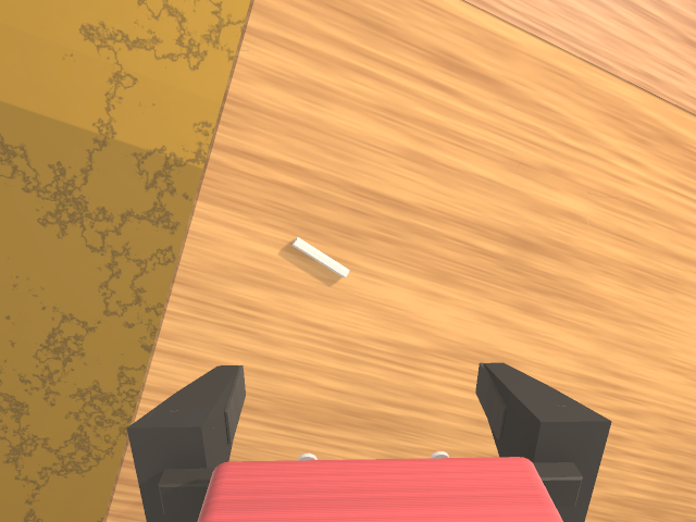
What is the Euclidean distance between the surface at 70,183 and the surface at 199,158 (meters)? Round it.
around 0.31 m
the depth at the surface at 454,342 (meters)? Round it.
around 0.3 m
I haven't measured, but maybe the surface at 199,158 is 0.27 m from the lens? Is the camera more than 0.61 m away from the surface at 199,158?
yes
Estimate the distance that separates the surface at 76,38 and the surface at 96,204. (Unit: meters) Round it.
around 0.37 m
